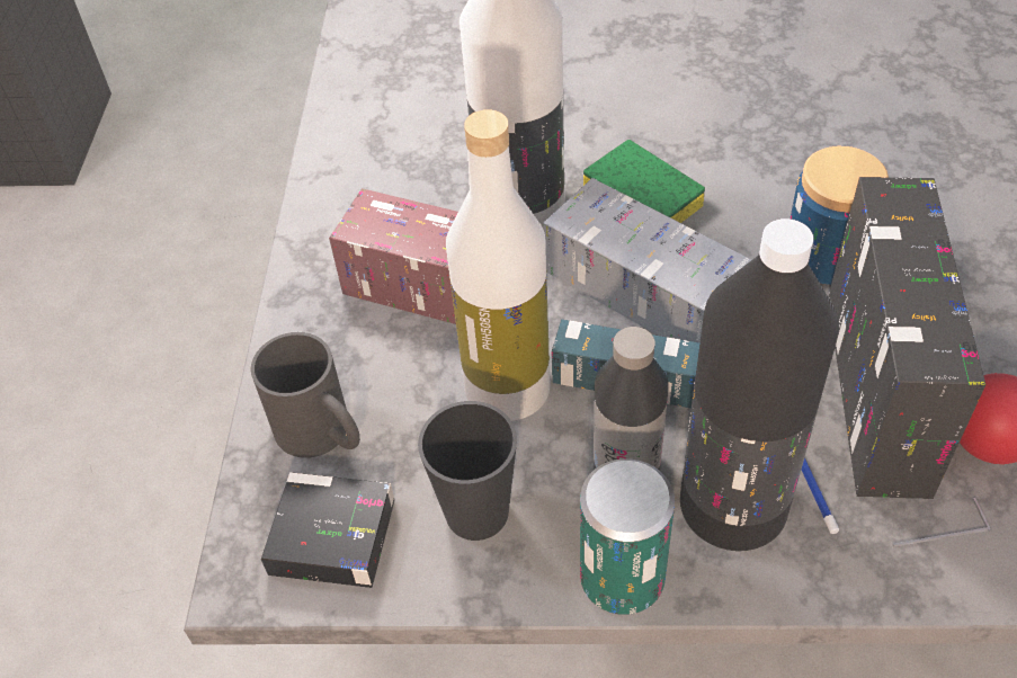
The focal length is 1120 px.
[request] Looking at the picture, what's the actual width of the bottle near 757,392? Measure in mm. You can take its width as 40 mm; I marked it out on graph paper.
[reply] 40 mm
